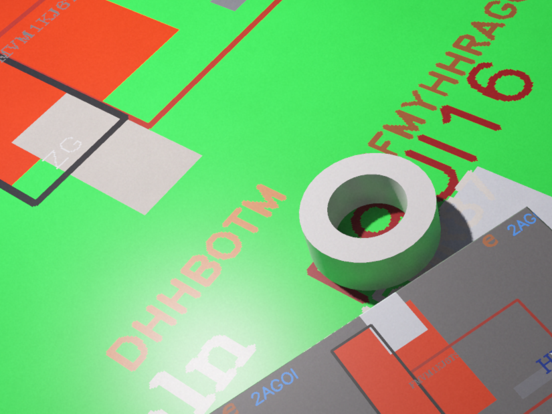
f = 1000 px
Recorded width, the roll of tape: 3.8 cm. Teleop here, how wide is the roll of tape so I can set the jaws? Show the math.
Real size = 3.8 cm (given)
There's nothing to calculate: the width is 3.8 cm.
